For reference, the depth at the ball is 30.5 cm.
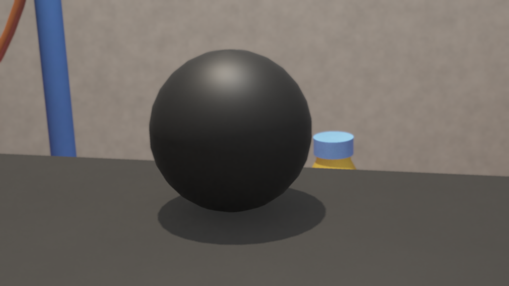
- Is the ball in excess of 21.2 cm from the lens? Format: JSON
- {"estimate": true}
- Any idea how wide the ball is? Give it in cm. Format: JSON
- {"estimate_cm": 6.4}
